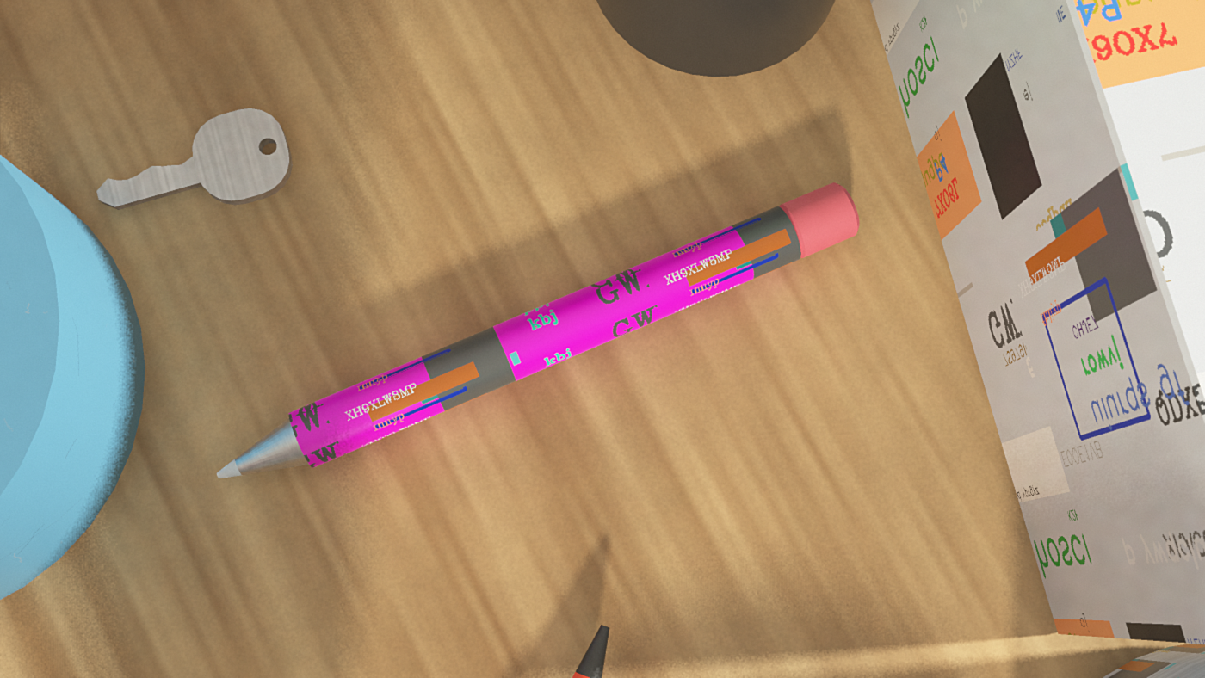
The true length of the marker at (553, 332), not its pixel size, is 5.8 inches.
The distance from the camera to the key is 11.2 inches.
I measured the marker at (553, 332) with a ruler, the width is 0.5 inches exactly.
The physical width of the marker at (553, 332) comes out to 0.5 inches.
